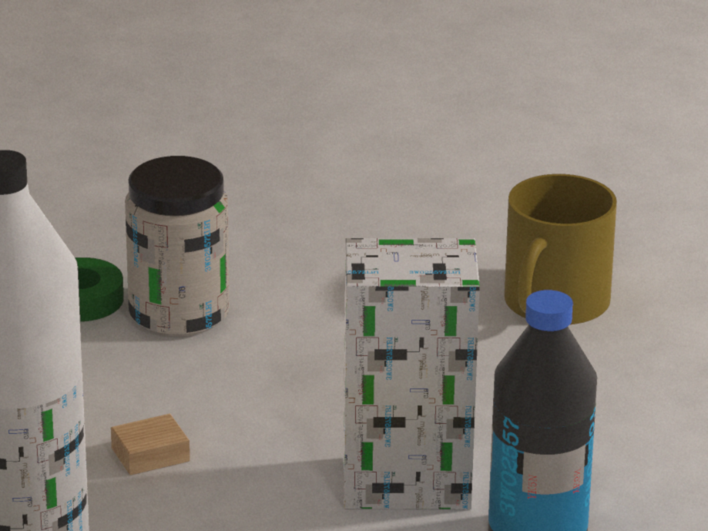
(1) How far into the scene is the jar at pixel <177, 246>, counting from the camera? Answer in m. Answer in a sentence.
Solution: The range from the camera to the jar at pixel <177, 246> is 2.21 m.
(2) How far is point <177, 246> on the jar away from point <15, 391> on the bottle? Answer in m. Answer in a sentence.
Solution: A string stretched from point <177, 246> on the jar to point <15, 391> on the bottle would measure 0.36 m.
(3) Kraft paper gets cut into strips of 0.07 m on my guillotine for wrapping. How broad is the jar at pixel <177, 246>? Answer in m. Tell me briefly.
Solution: In reality, the jar at pixel <177, 246> is 0.08 m wide.
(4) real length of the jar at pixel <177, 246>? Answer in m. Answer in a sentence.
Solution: Along its longest axis, the jar at pixel <177, 246> measures 0.14 m.
